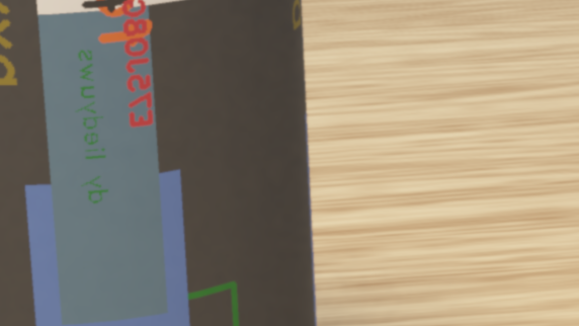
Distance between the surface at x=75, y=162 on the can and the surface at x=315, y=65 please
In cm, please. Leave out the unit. 33.6
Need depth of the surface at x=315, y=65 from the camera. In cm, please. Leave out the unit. 68
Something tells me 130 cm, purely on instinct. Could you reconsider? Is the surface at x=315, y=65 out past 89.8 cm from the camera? No.
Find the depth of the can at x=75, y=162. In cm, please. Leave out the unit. 34.8
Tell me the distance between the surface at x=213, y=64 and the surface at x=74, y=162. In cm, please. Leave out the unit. 2.5
